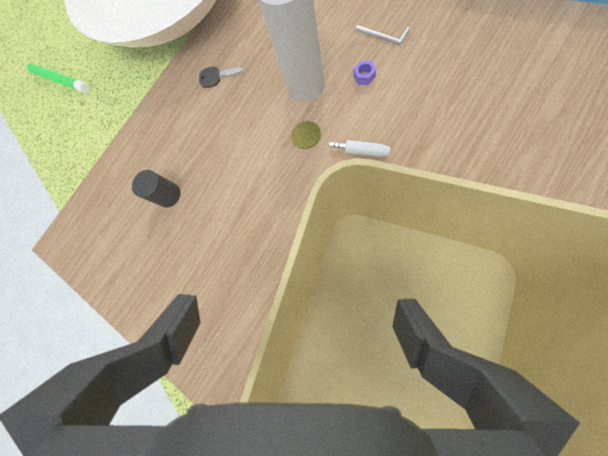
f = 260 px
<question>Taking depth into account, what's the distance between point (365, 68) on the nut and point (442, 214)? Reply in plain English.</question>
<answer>Straight-line distance, point (365, 68) on the nut to point (442, 214): 15.2 cm.</answer>
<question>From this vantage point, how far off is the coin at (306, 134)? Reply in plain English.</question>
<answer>Seen from the camera, the coin at (306, 134) lies at a depth of 21.7 cm.</answer>
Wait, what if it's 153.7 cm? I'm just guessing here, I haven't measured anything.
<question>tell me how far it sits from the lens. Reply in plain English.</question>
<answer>Along the camera's viewing axis, the coin at (306, 134) is 21.7 cm out.</answer>
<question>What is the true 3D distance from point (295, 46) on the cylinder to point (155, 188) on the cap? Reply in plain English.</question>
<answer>Measured in 3D, the distance from point (295, 46) on the cylinder to point (155, 188) on the cap is 14.5 cm.</answer>
